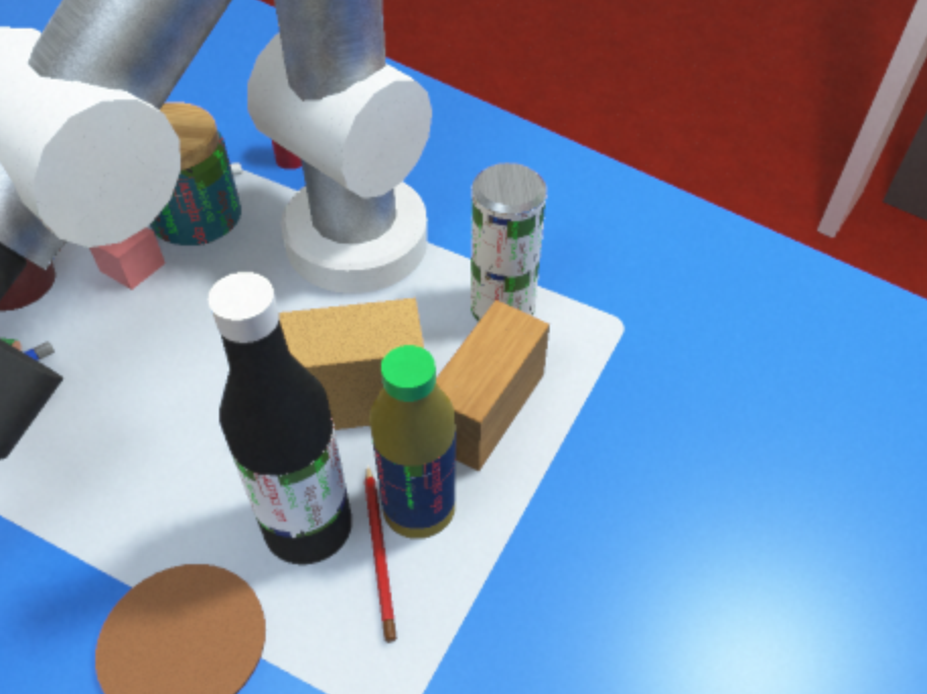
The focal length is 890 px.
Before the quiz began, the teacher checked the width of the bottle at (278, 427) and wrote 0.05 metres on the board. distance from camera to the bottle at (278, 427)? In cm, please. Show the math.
Physical size = 5.0 cm (given)
Opposite edges: (224, 435), (328, 400)
Apparent size = sqrt((328 - 224)^2 + (435 - 400)^2) = 110 px
Distance from the camera = focal length * physical size / apparent size = 890 * 5.0 / 110 = 40.5 cm
